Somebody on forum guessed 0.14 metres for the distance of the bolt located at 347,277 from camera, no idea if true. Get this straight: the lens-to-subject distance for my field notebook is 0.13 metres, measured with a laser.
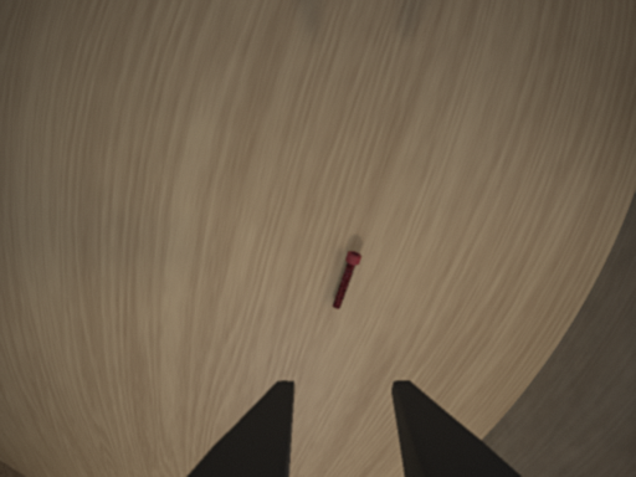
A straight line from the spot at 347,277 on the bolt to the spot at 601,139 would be 0.19 metres long.
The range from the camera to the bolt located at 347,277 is 0.17 metres.
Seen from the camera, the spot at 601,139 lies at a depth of 0.15 metres.
